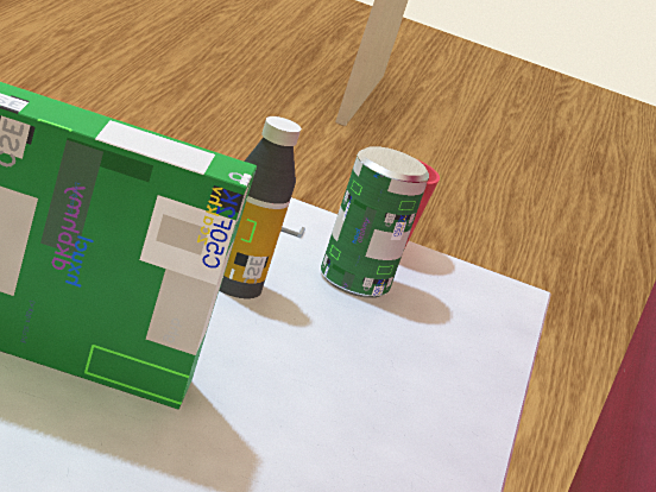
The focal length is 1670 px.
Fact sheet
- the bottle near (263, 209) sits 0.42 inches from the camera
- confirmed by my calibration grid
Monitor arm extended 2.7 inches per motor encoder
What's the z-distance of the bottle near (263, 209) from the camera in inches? About 54.4 inches, going by the photo. Is 0.42 inches a typo?
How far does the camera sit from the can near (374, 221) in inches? Its depth is about 57.3 inches.
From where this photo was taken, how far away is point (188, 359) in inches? Estimated at 47.1 inches.
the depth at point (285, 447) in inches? 47.7 inches, roughly.
